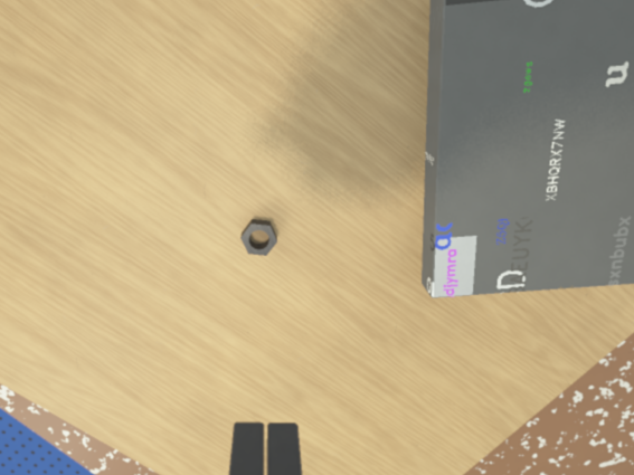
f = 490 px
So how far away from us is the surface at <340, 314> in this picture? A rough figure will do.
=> The camera is separated from the surface at <340, 314> by 32 cm.
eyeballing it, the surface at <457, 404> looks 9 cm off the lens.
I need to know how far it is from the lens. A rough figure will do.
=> The camera sees the surface at <457, 404> at a depth of 35 cm.
